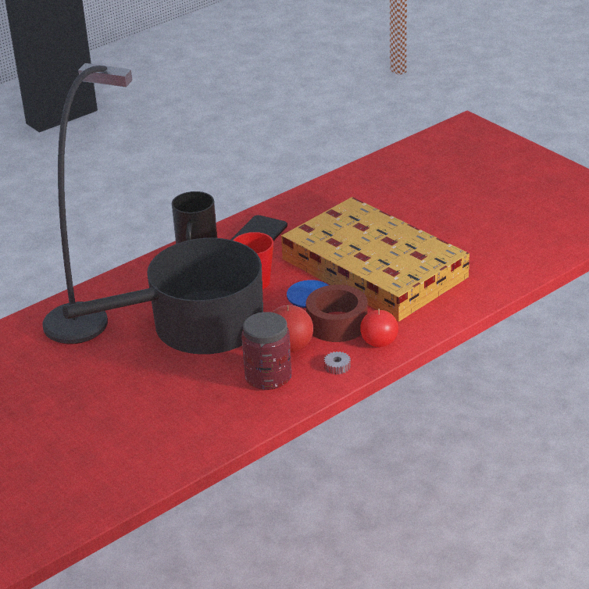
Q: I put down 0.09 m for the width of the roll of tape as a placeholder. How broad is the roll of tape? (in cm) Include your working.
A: Distance from the camera ≈ 250.4 cm
Opposite edges: (307, 313), (367, 313)
Span in pixels = 367 − 307 = 60 px
Focal length ≈ 1430 px
True span = distance from the camera × span in pixels / focal length = 250.4 × 60 / 1430 = 10.5 cm
